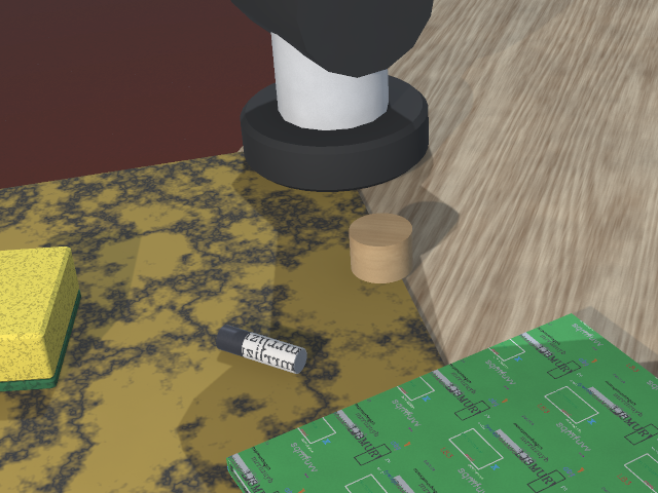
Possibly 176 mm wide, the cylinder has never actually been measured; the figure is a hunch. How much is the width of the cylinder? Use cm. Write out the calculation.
Depth ≈ 64.1 cm
Edges: (349, 249), (412, 246)
Apparent size = sqrt((412 - 349)^2 + (249 - 246)^2) = 63 px
Focal length ≈ 1080 px
Real size = depth * apparent size / focal length = 64.1 * 63 / 1080 = 3.7 cm
